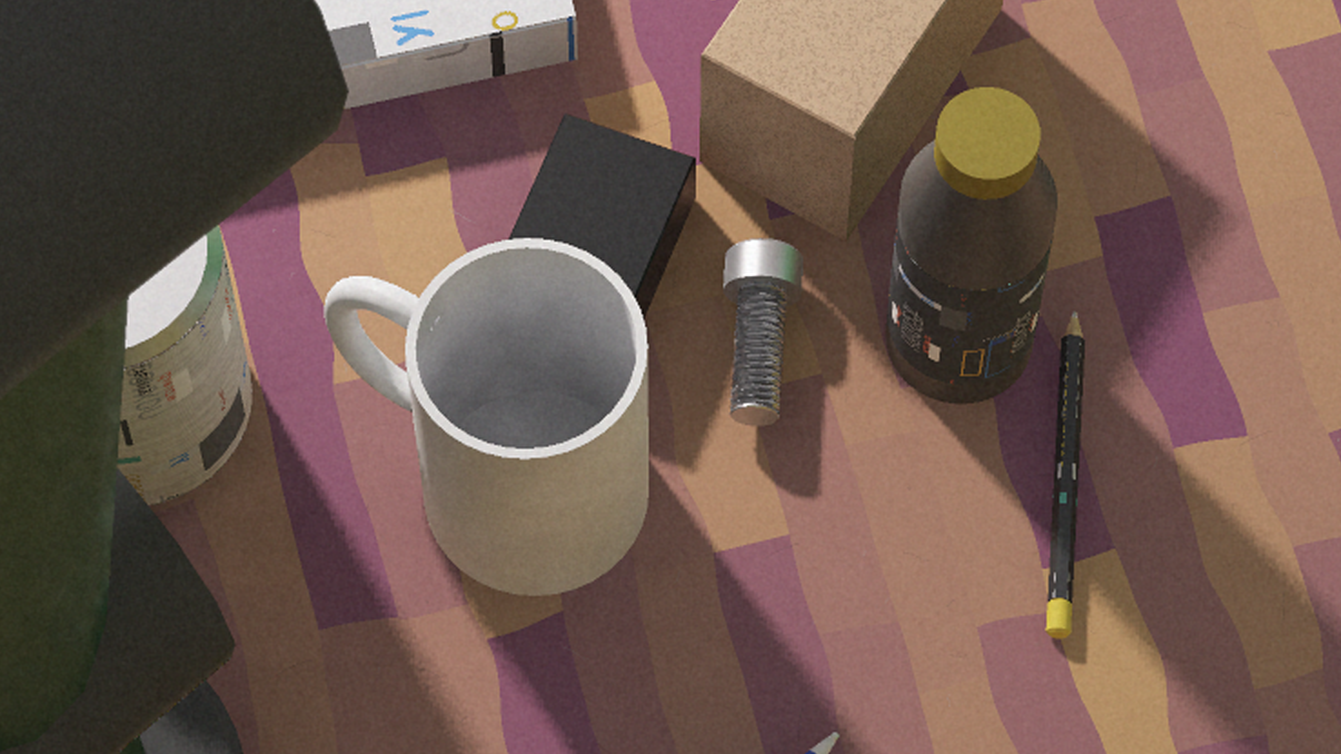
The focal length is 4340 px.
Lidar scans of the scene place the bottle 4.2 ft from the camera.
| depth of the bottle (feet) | 4.2 |
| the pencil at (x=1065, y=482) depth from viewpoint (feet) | 4.4 |
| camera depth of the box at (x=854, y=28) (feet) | 4.4 |
